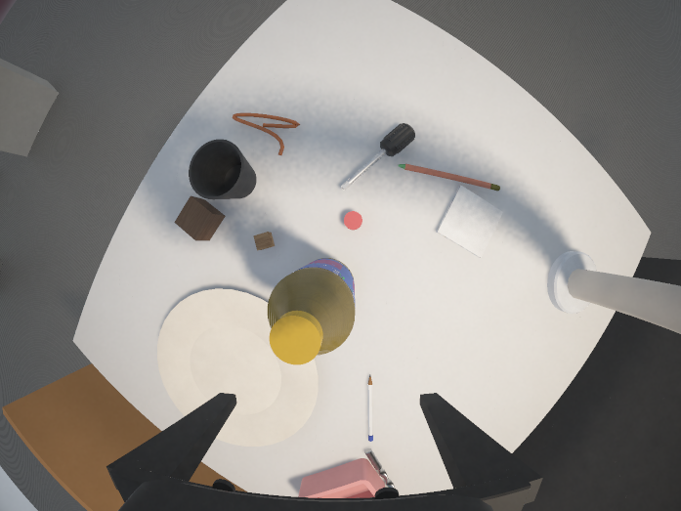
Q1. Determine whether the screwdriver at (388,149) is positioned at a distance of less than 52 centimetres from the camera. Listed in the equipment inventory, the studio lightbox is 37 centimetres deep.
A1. yes

